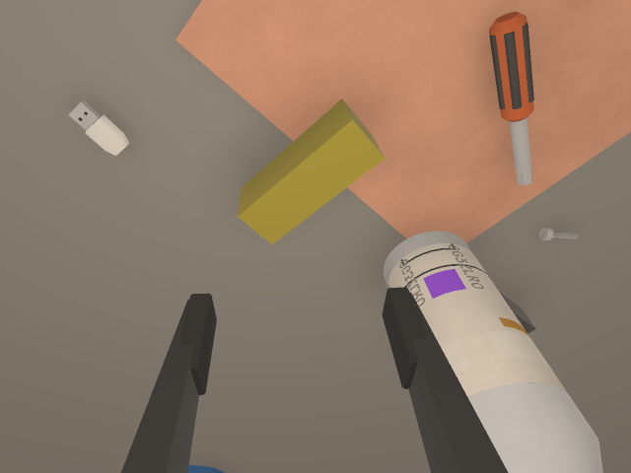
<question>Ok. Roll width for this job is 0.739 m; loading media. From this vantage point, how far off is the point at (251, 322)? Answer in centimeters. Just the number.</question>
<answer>33.5</answer>
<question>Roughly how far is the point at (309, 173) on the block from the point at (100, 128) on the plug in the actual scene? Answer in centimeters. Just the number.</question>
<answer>12.4</answer>
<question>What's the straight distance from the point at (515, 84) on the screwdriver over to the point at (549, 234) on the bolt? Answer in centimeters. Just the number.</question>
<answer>13.1</answer>
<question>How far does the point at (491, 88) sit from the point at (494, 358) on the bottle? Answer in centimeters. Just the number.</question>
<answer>15.1</answer>
